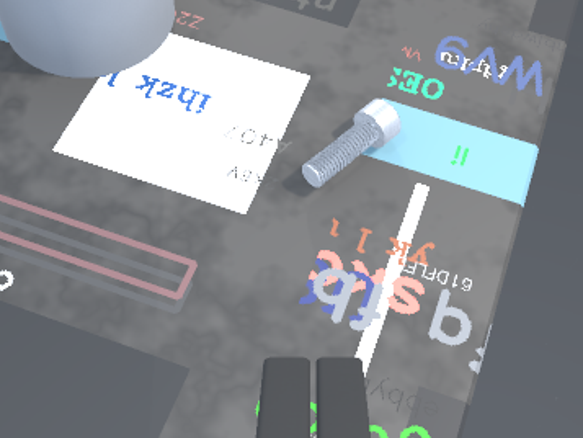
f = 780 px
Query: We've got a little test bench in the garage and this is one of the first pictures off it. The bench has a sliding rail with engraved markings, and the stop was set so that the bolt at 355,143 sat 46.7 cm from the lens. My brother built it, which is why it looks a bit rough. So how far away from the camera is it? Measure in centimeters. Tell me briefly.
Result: The camera depth at the bolt at 355,143 is 46.7 cm.
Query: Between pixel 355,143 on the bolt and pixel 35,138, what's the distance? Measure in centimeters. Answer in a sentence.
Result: Taking depth into account, pixel 355,143 on the bolt and pixel 35,138 are 19.6 cm apart.
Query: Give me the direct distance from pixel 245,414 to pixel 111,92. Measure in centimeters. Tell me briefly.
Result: Going straight from pixel 245,414 to pixel 111,92 covers 23.1 cm.
